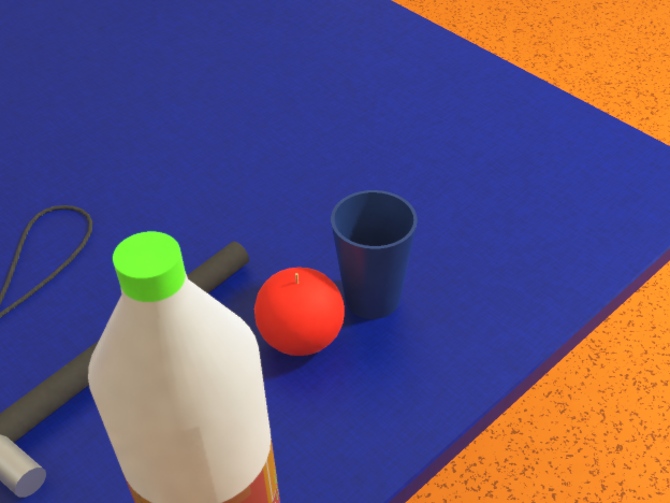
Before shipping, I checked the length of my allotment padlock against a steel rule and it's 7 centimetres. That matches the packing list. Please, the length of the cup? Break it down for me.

Depth ≈ 76.4 cm
Edges: (368, 190), (390, 312)
Size in the image = √((390 - 368)² + (312 - 190)²) = 124 px
Focal length ≈ 860 px
Real size = depth · size in the image / focal length = 76.4 · 124 / 860 = 11.0 cm
